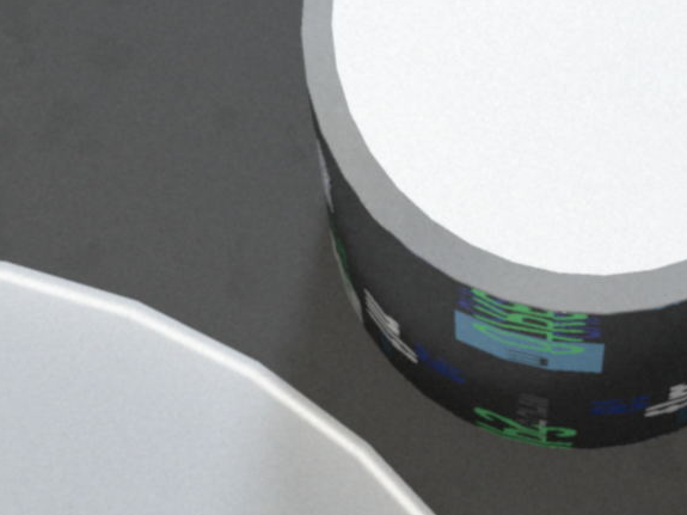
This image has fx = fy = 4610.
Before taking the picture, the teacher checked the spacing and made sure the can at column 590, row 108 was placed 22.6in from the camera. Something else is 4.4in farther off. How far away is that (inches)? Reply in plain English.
Going by the figure you gave, it's 27in.
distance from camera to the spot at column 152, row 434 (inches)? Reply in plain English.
The spot at column 152, row 434 has a depth from the camera of 26in.
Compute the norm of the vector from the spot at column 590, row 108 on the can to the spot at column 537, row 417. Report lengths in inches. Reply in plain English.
Measured point to point, the spot at column 590, row 108 on the can and the spot at column 537, row 417 are 3.4in apart.
